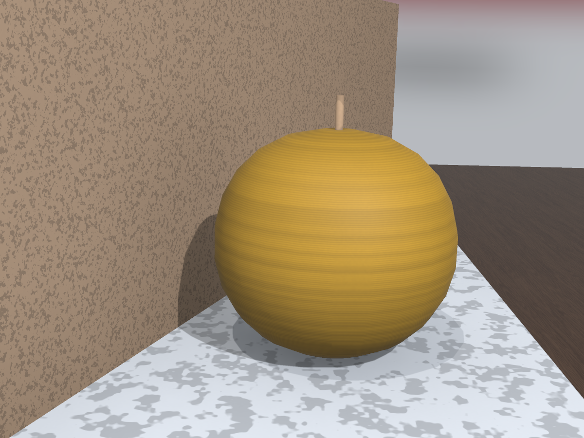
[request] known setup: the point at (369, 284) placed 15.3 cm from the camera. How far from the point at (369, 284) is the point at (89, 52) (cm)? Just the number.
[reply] 7.1
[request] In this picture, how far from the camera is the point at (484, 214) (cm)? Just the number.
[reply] 265.9
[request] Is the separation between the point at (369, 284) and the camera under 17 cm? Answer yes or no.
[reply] yes
